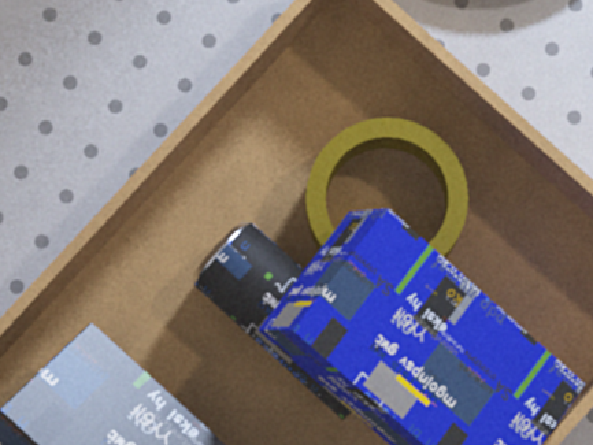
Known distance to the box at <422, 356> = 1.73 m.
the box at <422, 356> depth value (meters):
1.73
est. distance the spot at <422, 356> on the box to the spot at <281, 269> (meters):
0.12
